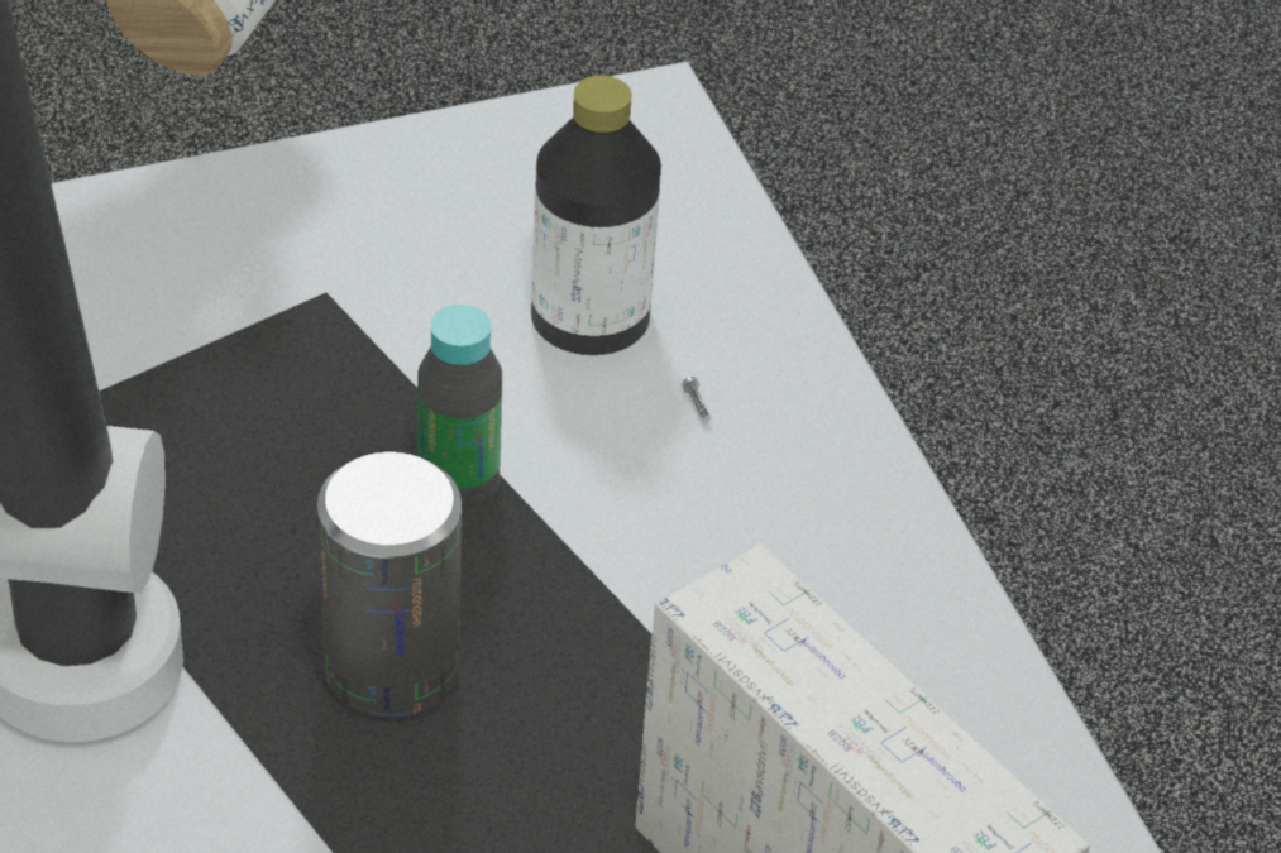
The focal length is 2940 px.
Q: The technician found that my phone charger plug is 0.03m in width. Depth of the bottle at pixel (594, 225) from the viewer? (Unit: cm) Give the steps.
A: Real size ≈ 6.4 cm
Opposite edges: (533, 212), (656, 218)
Size in pixels = √((656 - 533)² + (218 - 212)²) = 123 px
Distance = focal length · real size / size in pixels = 2940 · 6.4 / 123 = 153.0 cm
